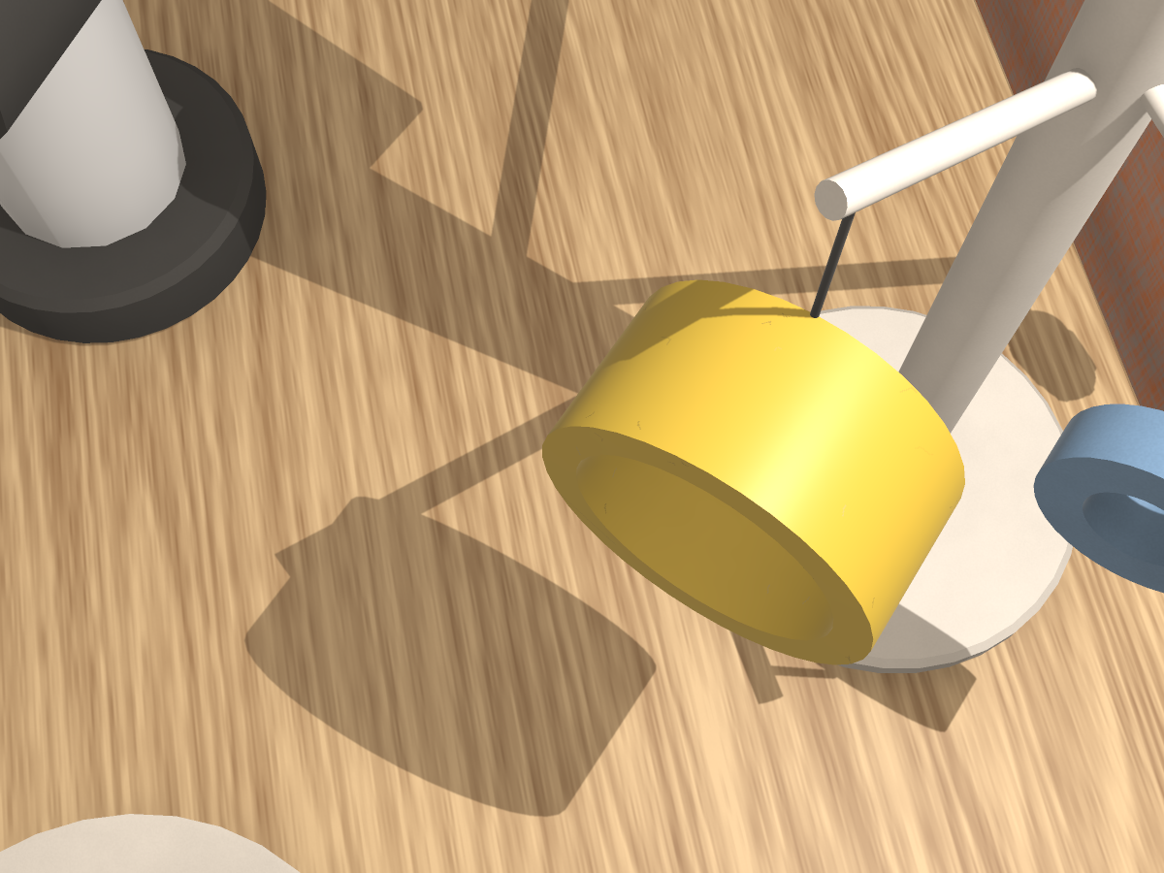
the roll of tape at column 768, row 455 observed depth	0.31 m
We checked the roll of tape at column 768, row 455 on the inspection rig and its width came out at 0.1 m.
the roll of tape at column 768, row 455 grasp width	0.1 m
